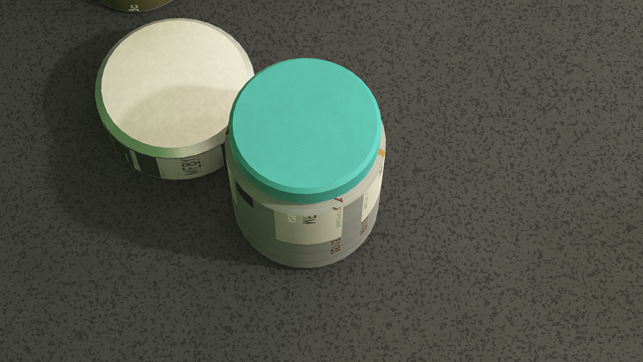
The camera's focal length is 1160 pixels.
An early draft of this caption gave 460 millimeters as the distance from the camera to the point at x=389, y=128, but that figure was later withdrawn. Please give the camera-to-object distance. 641 millimeters
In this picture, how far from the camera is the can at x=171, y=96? 608 millimeters
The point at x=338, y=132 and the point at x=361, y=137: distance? 11 millimeters
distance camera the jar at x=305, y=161 526 millimeters
